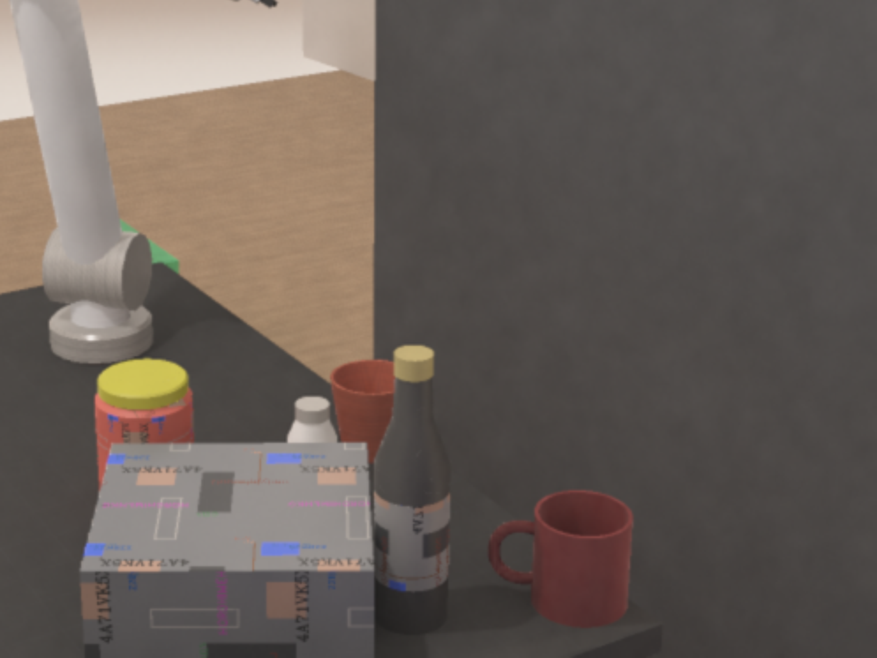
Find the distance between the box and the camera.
It's 4.2 feet away.
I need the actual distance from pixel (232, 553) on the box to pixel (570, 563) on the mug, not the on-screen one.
The distance is about 0.9 feet.
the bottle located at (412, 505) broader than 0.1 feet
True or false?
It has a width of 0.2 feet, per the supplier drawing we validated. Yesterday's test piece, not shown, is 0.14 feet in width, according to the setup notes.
True.
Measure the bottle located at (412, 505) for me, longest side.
0.8 feet.
